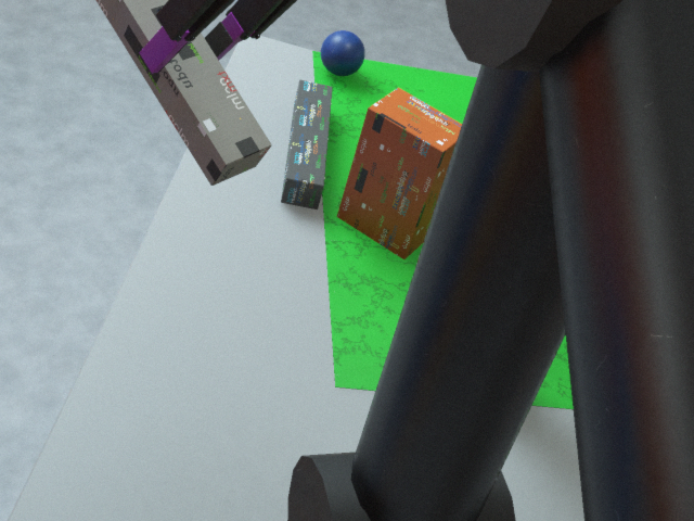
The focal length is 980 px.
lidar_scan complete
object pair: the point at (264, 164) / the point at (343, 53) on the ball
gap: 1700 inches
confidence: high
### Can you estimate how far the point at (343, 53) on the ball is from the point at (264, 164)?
It looks closer to 9 inches, so I'd double-check that 1700 inches.

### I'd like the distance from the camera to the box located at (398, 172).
roughly 40 inches

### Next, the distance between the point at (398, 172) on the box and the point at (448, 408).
roughly 22 inches

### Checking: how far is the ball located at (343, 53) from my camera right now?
roughly 50 inches

